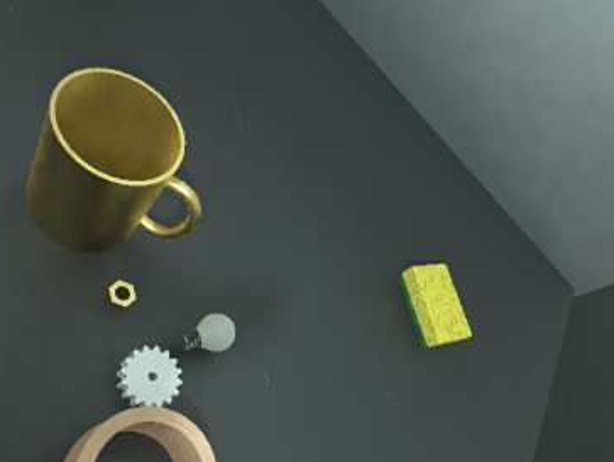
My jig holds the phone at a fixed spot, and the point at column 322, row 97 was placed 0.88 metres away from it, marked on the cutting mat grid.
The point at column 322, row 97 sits 0.88 metres from the camera.
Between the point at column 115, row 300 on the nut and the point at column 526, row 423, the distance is 0.662 metres.
